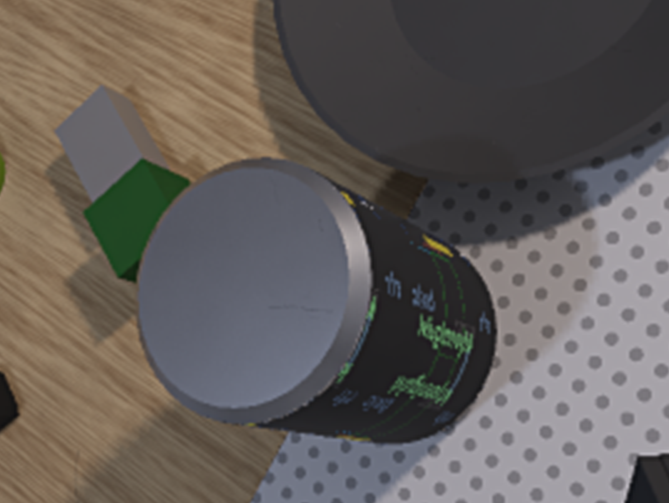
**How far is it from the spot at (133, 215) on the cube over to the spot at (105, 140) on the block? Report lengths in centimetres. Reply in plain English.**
The segment joining the spot at (133, 215) on the cube and the spot at (105, 140) on the block has a length of 4.5 centimetres.

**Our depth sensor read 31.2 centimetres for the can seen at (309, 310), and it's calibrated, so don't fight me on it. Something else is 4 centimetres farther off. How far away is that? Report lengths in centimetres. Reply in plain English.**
It works out to 35.2 centimetres.

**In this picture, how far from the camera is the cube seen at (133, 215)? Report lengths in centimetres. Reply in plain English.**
Measured from the camera, the cube seen at (133, 215) is 43.9 centimetres away.

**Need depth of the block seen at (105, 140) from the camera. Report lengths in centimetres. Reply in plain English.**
The block seen at (105, 140) is at a depth of 46.9 centimetres.

